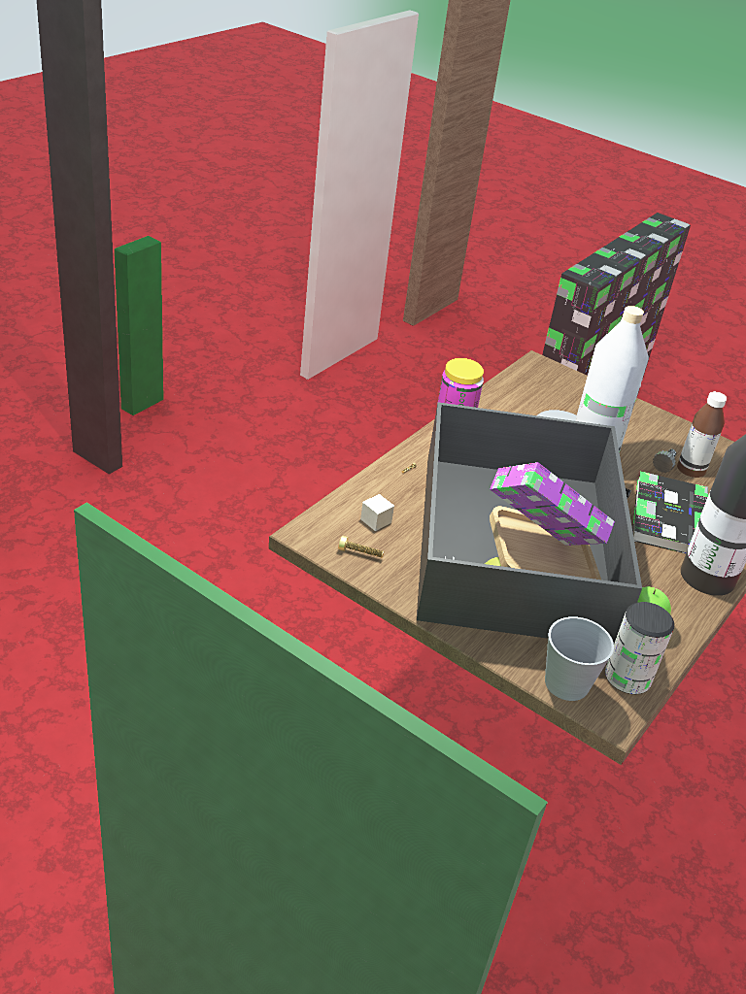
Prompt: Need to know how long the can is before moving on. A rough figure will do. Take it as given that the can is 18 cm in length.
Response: 18 cm.

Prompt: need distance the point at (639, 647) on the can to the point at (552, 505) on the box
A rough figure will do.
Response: 33 cm

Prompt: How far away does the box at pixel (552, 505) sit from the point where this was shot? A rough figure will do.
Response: It's 213 cm away.

